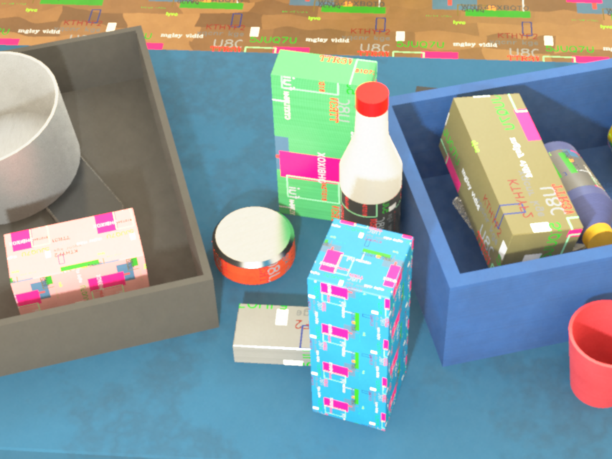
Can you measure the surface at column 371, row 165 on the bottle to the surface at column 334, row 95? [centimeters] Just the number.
8.5

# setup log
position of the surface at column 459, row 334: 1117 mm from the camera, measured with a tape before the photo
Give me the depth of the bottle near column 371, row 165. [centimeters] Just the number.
111.2

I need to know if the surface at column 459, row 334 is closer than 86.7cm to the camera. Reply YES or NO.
NO.

